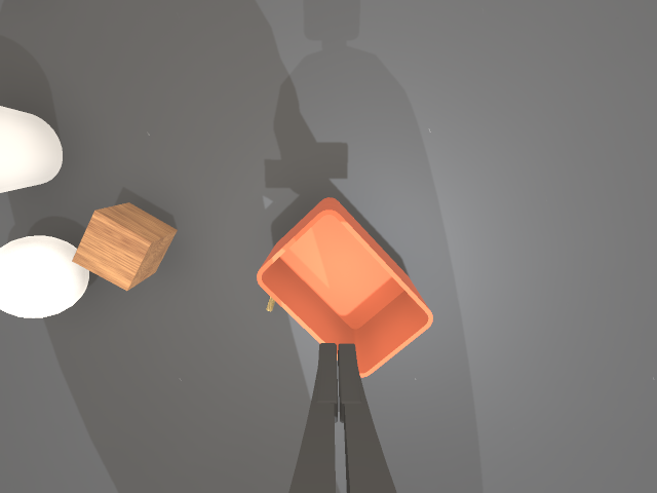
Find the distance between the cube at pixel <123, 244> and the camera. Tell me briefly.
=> The camera is 226 mm from the cube at pixel <123, 244>.
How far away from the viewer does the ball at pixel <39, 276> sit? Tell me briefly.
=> That's 221 mm.
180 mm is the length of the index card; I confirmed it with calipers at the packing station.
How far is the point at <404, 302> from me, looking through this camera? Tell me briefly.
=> Roughly 255 mm from the viewpoint.
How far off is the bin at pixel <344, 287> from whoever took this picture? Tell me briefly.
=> The bin at pixel <344, 287> sits about 270 mm away.
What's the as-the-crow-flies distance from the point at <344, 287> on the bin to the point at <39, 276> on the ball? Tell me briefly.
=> About 201 mm.
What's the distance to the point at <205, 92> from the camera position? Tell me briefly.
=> Its depth is about 239 mm.
